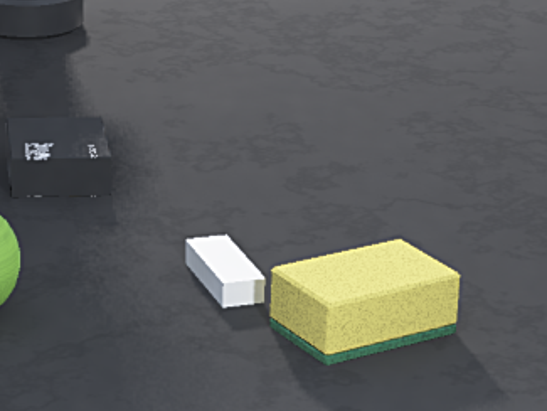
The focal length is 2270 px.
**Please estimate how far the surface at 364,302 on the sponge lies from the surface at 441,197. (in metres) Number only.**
0.28

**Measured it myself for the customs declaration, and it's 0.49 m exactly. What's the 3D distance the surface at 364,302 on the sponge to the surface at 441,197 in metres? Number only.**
0.49

